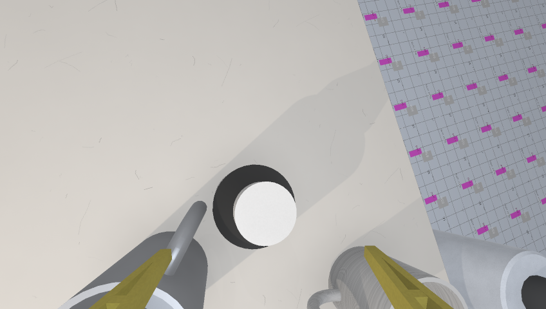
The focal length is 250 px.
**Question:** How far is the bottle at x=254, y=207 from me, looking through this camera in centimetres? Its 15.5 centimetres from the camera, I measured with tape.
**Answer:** It's 15.5 cm, as stated.

